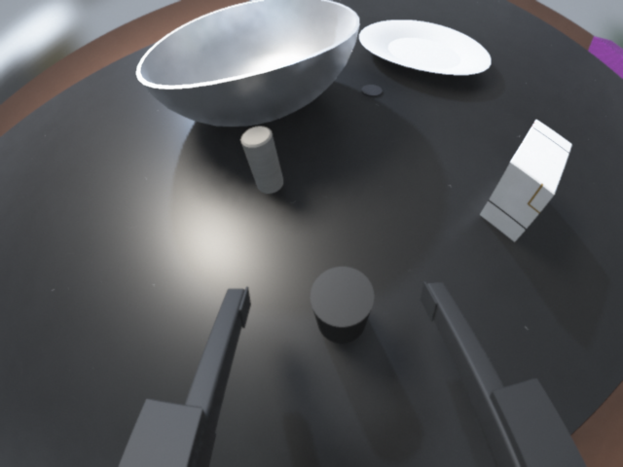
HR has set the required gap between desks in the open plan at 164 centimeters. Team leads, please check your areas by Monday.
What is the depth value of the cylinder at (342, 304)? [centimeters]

Roughly 12.4 centimeters.

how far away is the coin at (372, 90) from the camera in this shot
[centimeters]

Roughly 26.7 centimeters.

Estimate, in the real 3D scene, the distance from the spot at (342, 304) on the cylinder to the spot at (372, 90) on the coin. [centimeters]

Roughly 22.6 centimeters.

